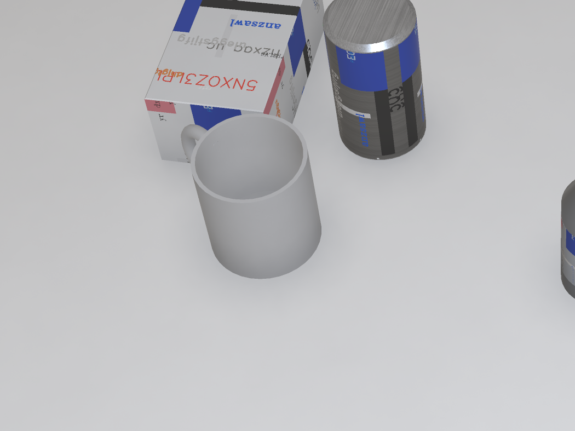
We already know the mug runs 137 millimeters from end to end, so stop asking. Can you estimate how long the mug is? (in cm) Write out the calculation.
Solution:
Actual span ≈ 13.7 cm (from the question)
So the length is 13.7 cm.
